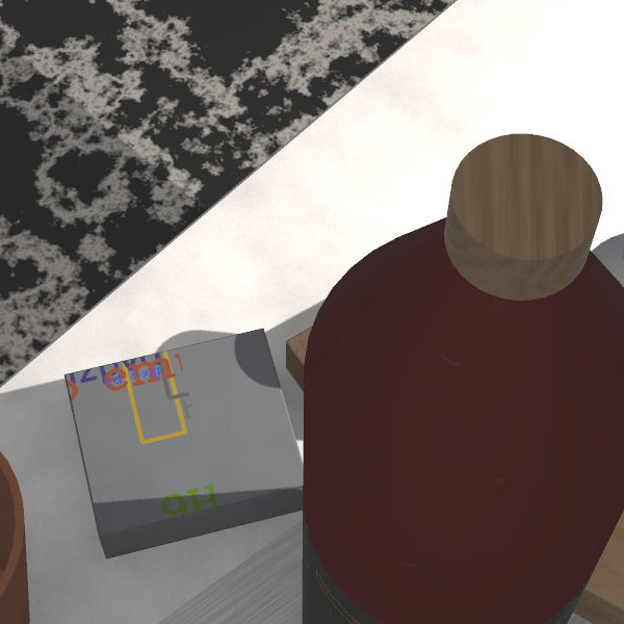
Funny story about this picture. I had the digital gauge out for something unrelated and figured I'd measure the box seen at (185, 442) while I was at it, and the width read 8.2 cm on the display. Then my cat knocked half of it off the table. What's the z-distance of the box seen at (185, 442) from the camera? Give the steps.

Physical size = 8.2 cm (your figure)
Edge pixels: (84, 466), (289, 418)
Size in pixels = sqrt((289 - 84)**2 + (466 - 418)**2) = 211 px
Focal length ~ 1510 px
Distance = focal length * physical size / size in pixels = 1510 * 8.2 / 211 = 58.7 cm
